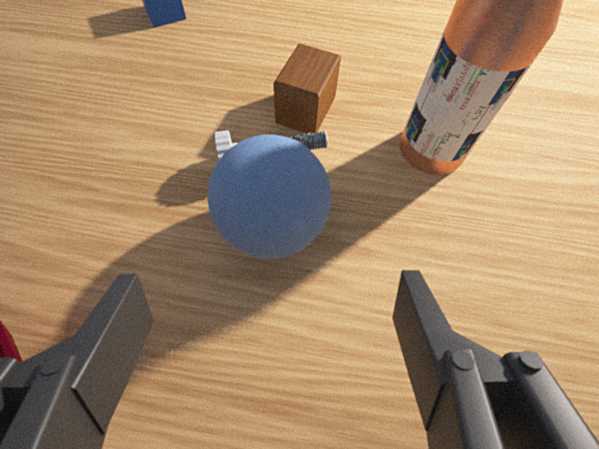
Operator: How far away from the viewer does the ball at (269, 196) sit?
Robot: 16.1 centimeters
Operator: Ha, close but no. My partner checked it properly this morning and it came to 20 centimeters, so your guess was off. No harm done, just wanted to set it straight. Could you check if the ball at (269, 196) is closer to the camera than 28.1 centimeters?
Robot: yep
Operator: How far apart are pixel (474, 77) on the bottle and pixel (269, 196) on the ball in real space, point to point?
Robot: 14.6 centimeters
